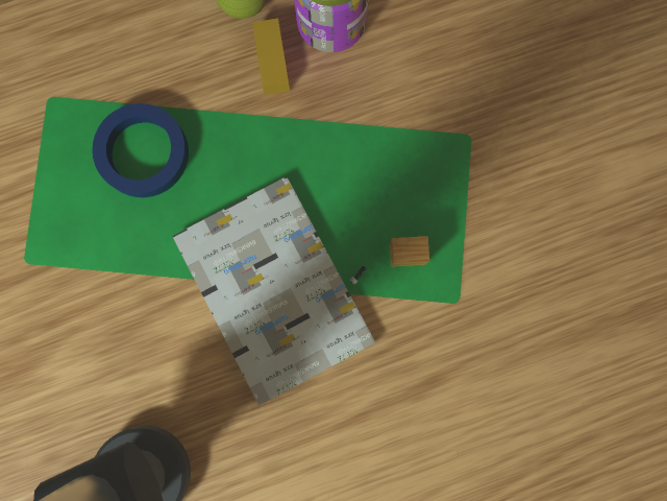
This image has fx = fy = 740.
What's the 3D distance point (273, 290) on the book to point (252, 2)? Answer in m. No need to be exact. 0.34
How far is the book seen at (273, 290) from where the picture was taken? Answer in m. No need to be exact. 0.86
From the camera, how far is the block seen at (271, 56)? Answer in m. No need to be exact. 0.88
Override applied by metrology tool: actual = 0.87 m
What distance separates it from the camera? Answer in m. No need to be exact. 0.87
